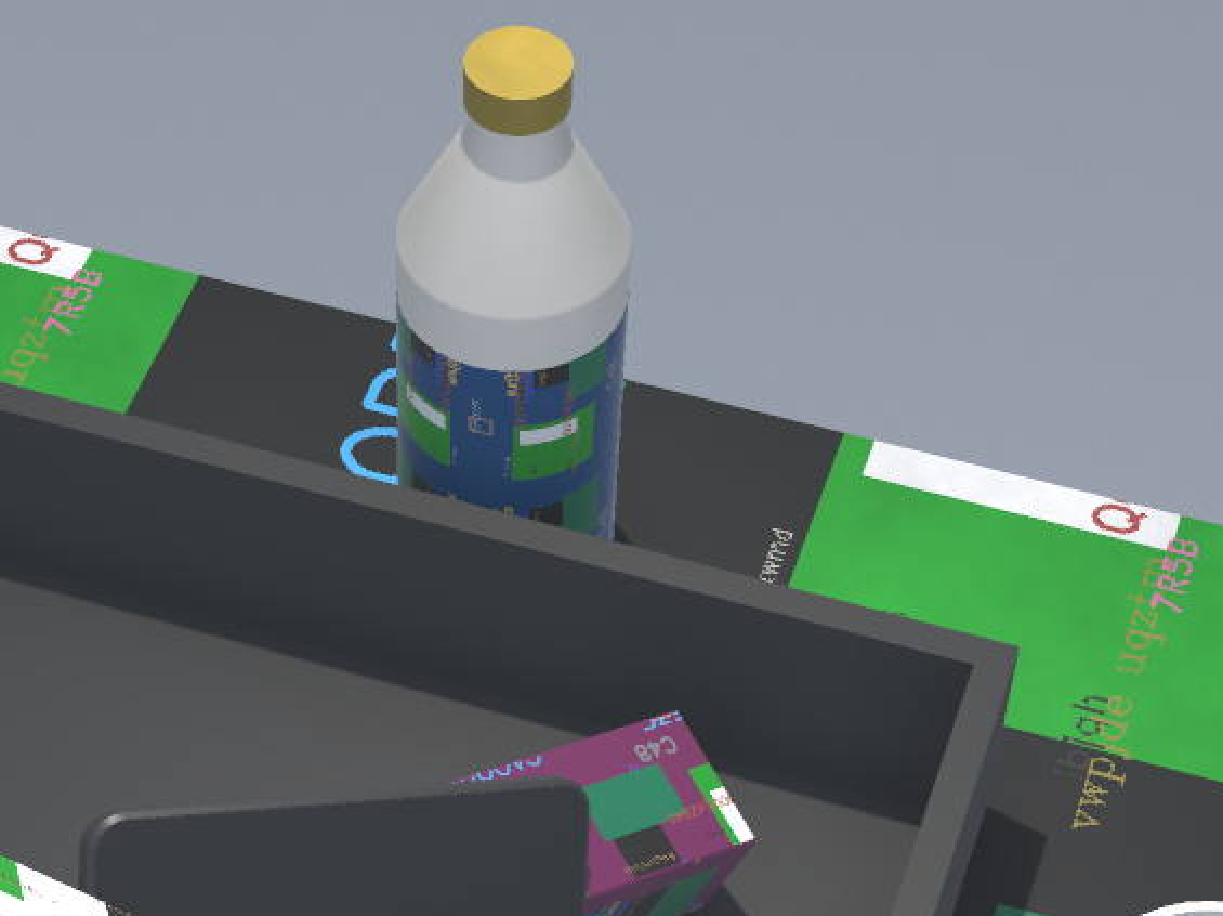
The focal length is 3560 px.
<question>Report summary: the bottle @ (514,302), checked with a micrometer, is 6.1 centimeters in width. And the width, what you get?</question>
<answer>The answer is 6.1 centimeters.</answer>
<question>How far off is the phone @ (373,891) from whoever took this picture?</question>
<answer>The camera is 88.2 centimeters from the phone @ (373,891).</answer>
